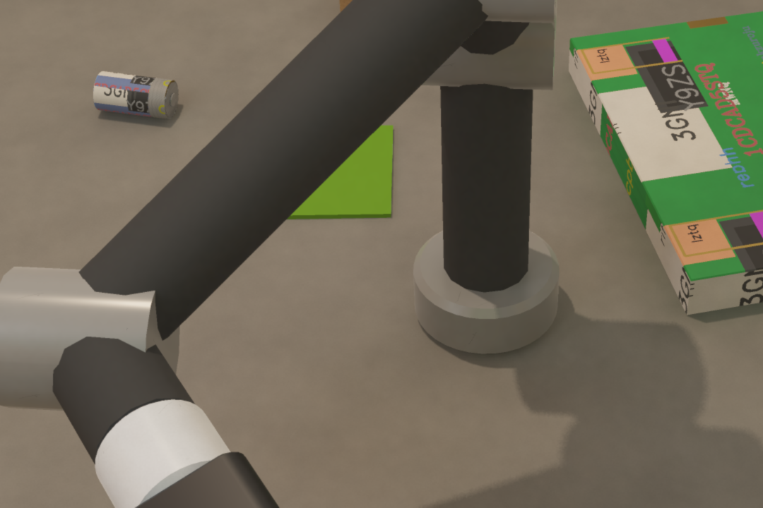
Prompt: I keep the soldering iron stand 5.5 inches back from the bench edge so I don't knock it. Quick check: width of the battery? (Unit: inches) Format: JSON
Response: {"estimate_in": 1}

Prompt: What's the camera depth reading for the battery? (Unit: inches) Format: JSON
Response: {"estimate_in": 42.4}

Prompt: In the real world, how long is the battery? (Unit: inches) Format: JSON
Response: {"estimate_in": 2.2}

